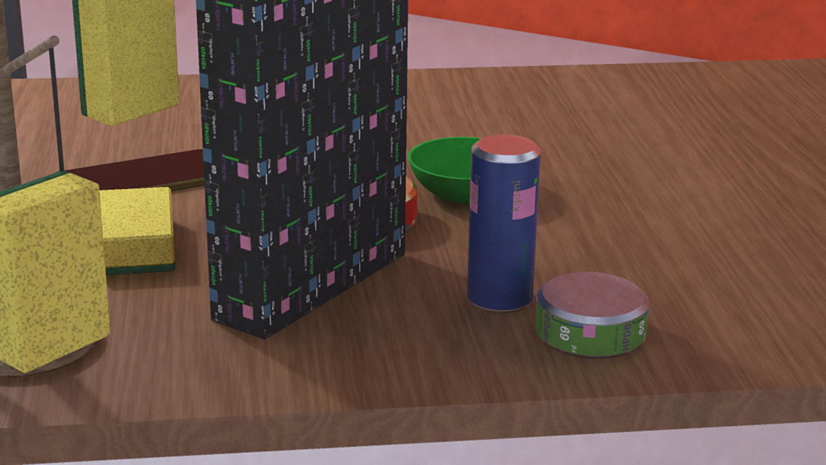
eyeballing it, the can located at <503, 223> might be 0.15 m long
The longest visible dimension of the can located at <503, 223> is 0.14 m.
